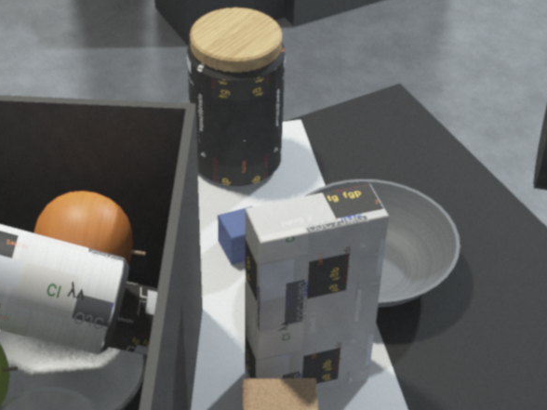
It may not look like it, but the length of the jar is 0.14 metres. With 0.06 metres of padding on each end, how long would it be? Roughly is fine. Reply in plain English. That comes to 0.26 metres.
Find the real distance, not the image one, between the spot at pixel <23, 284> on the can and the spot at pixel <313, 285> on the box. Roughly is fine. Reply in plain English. The direct distance between the spot at pixel <23, 284> on the can and the spot at pixel <313, 285> on the box works out to 0.2 metres.
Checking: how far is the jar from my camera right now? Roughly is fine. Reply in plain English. The depth of the jar is 0.91 metres.
